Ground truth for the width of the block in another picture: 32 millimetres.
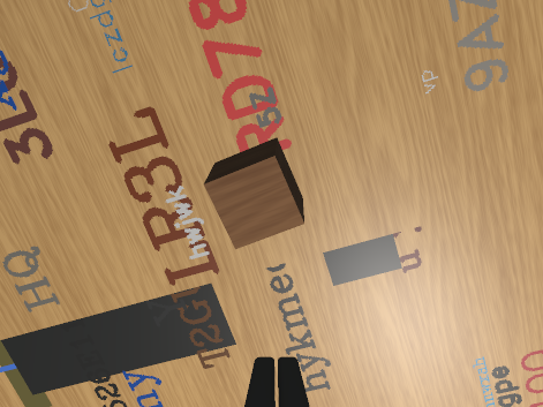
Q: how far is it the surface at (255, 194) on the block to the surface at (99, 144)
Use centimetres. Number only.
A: 9.8
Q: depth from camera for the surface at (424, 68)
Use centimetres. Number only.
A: 25
